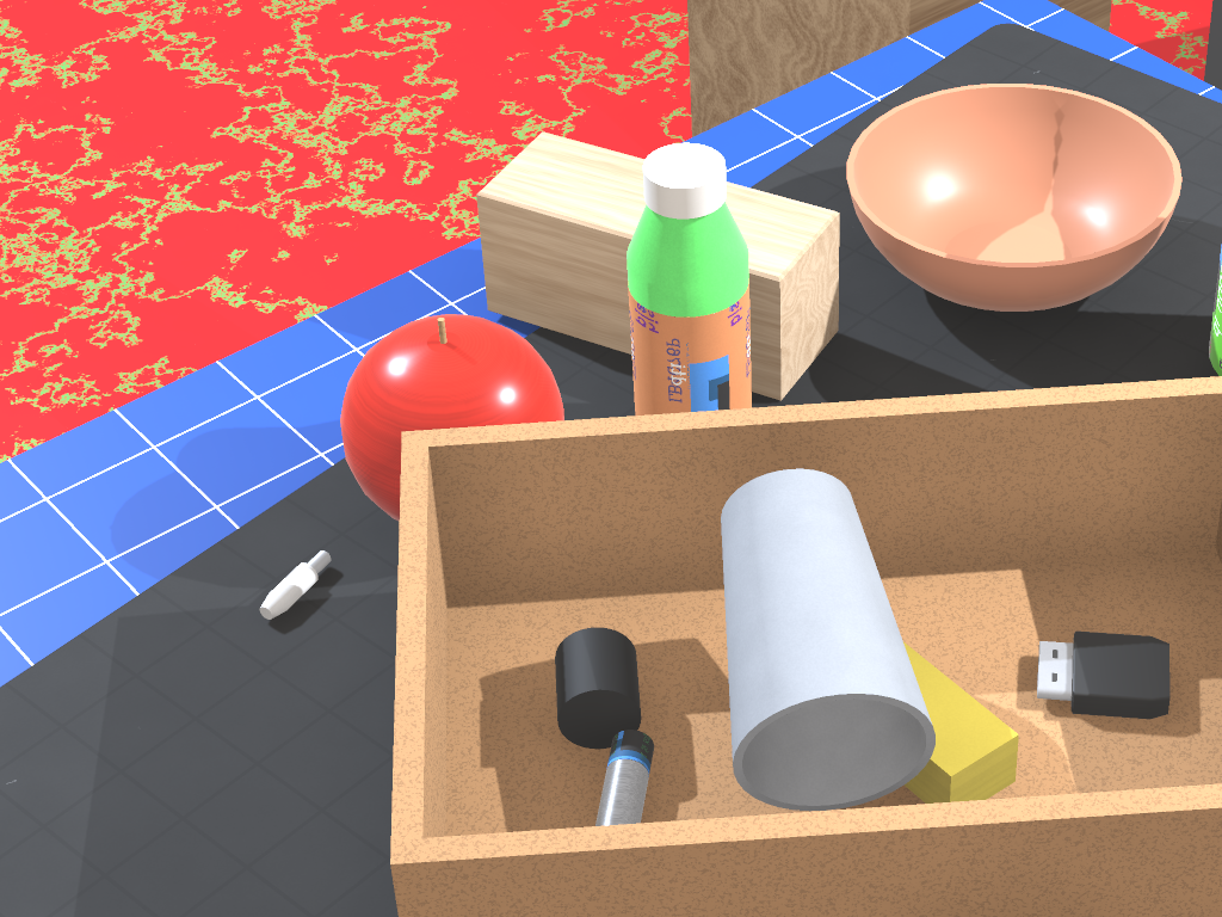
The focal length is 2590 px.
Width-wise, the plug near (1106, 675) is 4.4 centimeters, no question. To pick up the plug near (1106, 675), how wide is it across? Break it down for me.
Physical span ~ 4.4 cm (from the question)
So the width is 4.4 cm.
